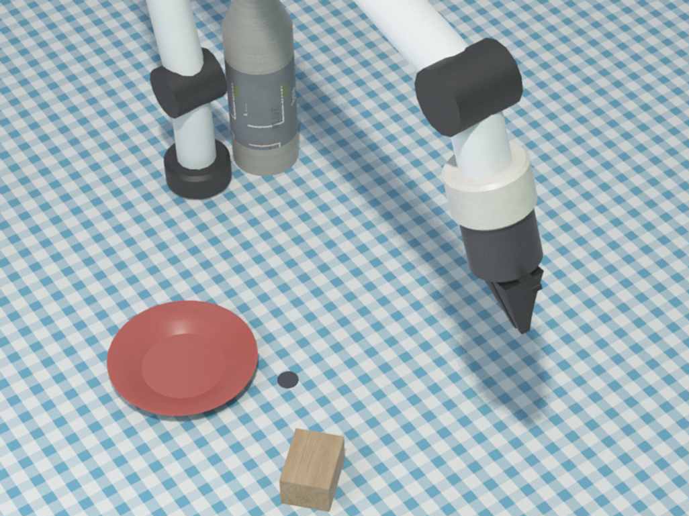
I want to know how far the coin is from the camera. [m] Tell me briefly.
Somewhere near 1.69 meters.

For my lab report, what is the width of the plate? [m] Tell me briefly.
Roughly 0.15 meters.

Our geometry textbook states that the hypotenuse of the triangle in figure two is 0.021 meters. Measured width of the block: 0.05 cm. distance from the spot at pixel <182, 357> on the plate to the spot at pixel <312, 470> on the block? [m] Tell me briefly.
Around 0.22 meters.

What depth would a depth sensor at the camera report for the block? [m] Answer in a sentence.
The camera is 1.57 meters from the block.

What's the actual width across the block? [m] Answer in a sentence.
Roughly 0.05 meters. The 0.05 cm figure must have the wrong number or unit.

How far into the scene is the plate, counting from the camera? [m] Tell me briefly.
Somewhere near 1.71 meters.

